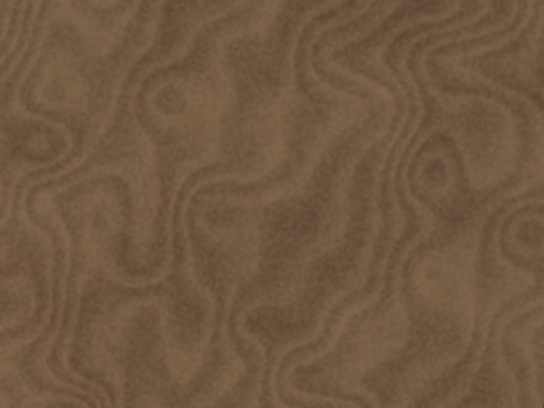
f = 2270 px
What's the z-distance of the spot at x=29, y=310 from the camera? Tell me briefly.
Maybe 574 mm.
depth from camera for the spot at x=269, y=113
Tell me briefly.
572 mm.
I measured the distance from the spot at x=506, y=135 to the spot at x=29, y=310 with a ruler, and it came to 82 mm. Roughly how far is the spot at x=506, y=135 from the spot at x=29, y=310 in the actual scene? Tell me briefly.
82 mm
